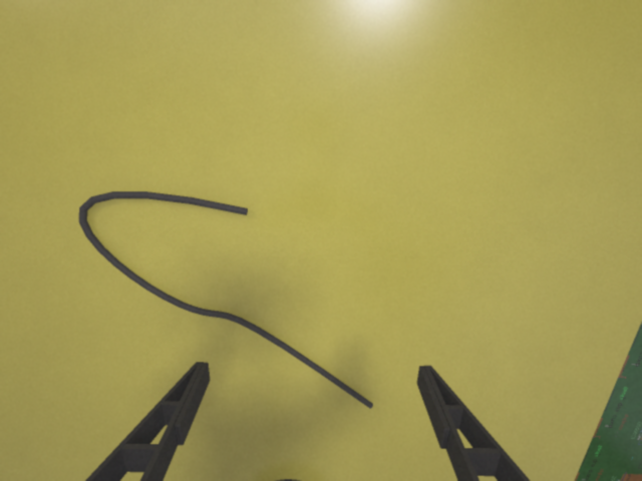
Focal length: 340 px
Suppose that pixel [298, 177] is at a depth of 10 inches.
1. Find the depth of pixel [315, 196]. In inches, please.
10.2 inches.
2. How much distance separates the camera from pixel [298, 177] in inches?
10 inches.
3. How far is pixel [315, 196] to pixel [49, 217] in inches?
8.2 inches.
